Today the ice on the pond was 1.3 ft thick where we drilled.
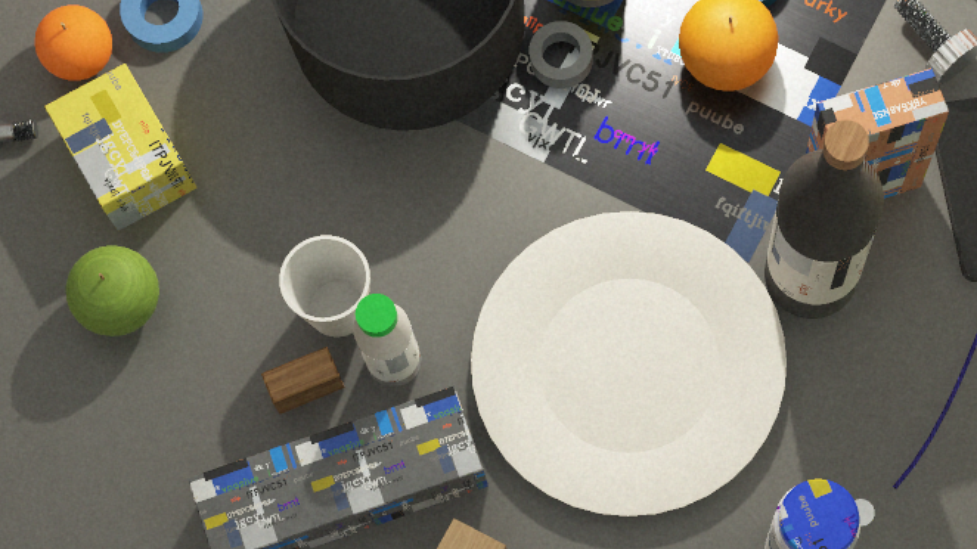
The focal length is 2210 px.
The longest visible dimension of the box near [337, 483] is 0.7 ft.
